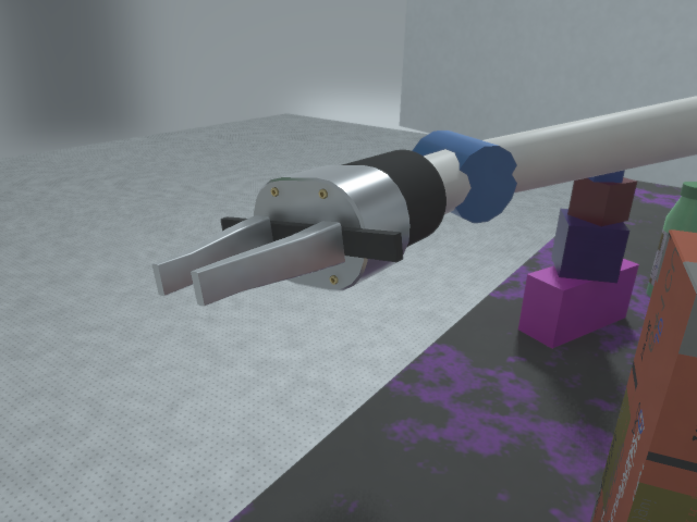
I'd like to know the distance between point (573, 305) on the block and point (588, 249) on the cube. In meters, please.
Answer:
0.056
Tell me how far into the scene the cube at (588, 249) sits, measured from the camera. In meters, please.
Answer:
0.535
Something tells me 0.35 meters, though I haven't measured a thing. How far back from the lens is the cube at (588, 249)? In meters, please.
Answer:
0.535
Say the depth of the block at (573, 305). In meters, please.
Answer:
0.542
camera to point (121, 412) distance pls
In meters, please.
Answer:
1.495
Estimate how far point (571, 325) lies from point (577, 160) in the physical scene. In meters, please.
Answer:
0.22
